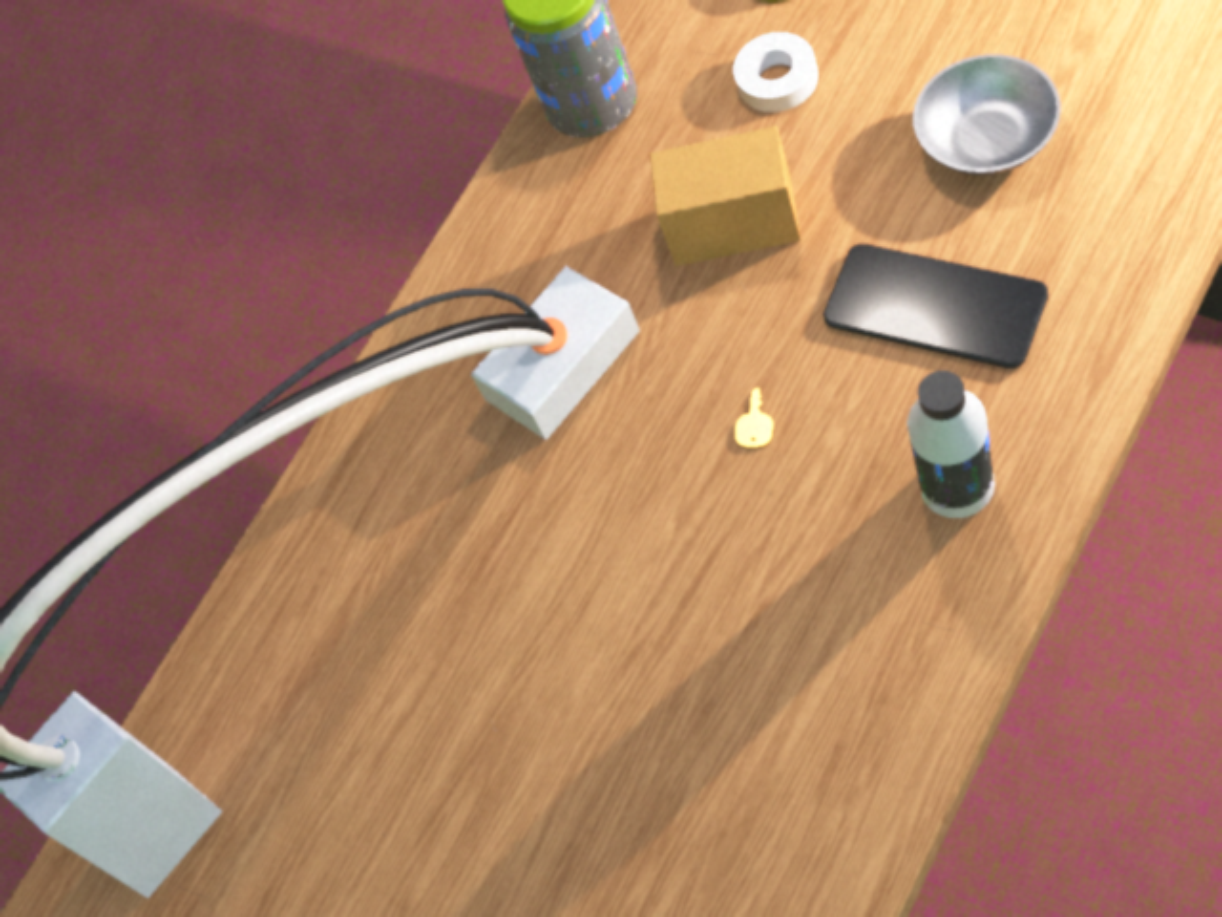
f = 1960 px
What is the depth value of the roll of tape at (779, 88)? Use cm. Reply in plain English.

In camera coordinates, the roll of tape at (779, 88) has a depth of 155cm.

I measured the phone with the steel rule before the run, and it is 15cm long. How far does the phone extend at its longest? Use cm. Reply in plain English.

The overall length of the phone works out to 15cm.

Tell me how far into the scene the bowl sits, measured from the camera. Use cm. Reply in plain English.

The range from the camera to the bowl is 150cm.

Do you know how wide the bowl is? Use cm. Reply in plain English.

The bowl has a width of 10cm.

